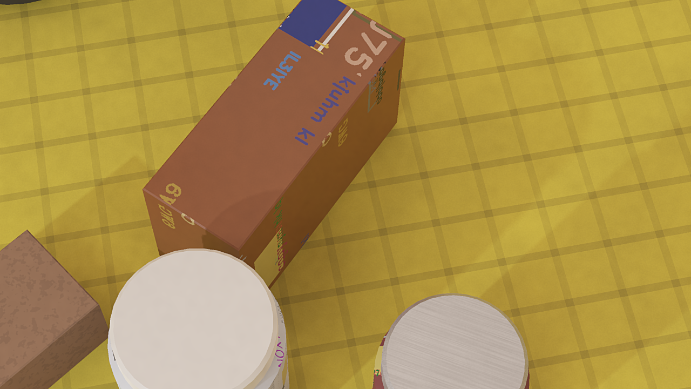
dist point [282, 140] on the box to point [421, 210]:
121mm
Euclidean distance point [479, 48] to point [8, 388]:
346mm
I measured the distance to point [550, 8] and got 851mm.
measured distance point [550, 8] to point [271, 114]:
232mm
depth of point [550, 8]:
851mm
